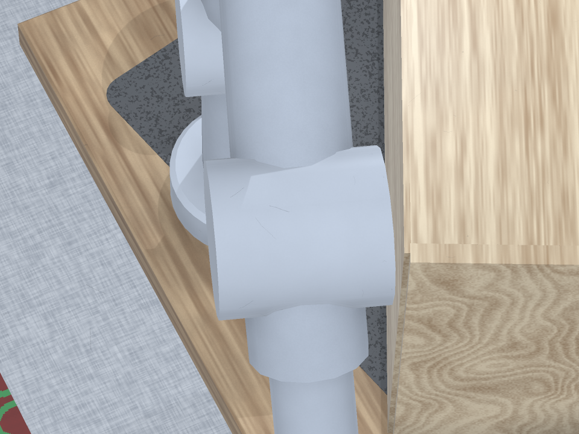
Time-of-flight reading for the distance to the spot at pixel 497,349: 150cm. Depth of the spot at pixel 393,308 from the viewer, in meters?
1.54 m.
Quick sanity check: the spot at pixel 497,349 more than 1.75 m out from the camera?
No.
